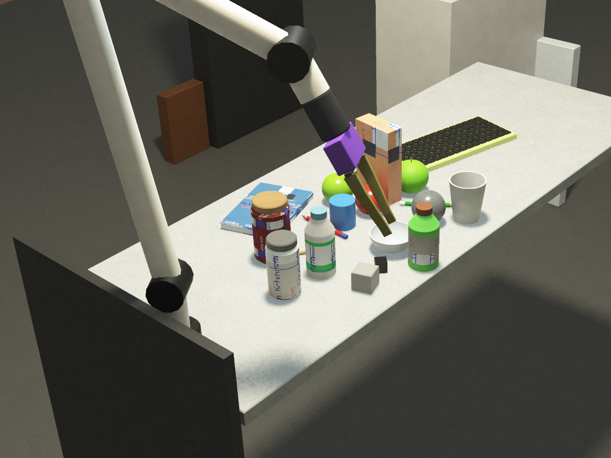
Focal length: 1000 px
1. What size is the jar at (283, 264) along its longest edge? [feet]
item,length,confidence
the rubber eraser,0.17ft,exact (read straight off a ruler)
around 0.4ft
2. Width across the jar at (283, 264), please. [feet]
around 0.2ft
